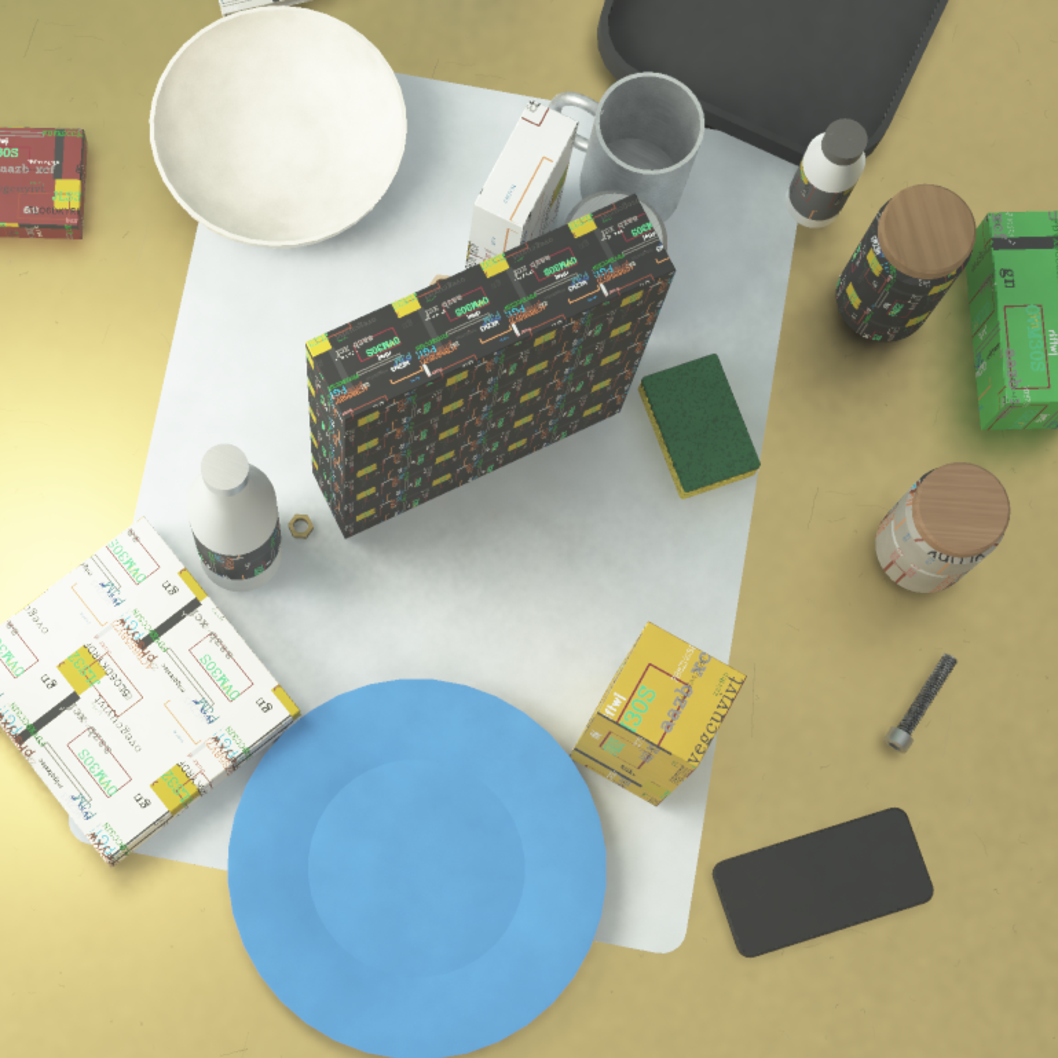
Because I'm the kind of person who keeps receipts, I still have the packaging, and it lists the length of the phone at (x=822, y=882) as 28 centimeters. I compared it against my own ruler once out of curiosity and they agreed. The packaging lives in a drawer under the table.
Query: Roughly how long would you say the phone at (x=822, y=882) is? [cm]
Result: 28 centimeters
